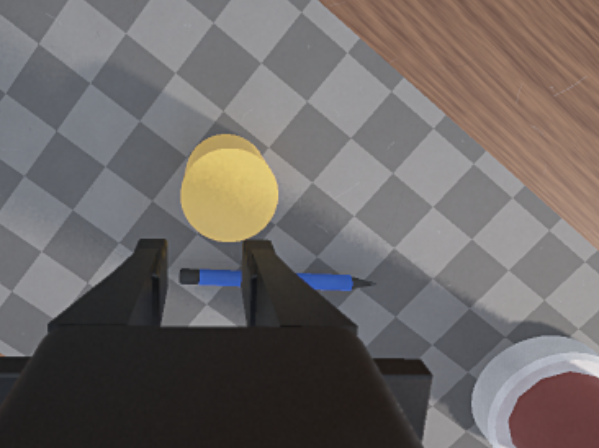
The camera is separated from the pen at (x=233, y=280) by 10 in.
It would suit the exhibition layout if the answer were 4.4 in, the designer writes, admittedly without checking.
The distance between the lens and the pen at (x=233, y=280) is 10 in.
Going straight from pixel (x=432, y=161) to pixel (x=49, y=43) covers 8.8 in.
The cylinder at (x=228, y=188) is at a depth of 7.7 in.
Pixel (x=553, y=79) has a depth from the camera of 10.4 in.
